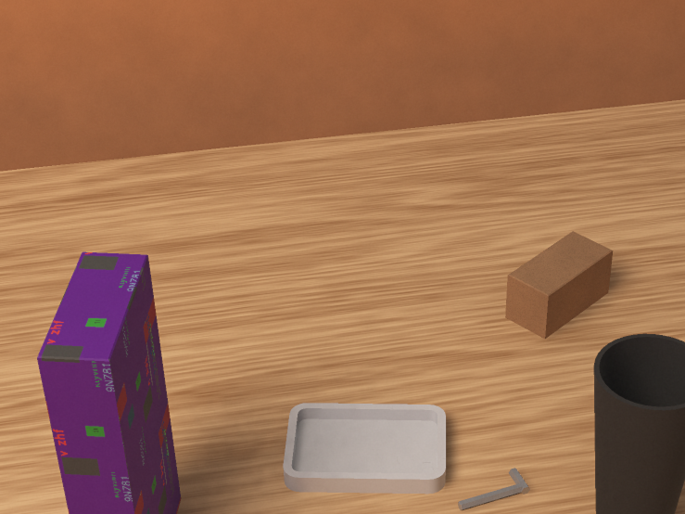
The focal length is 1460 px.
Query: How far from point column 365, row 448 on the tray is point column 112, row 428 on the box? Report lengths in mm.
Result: about 229 millimeters
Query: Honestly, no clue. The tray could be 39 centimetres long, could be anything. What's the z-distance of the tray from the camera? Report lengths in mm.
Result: about 939 millimeters
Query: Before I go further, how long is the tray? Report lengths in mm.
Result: about 101 millimeters
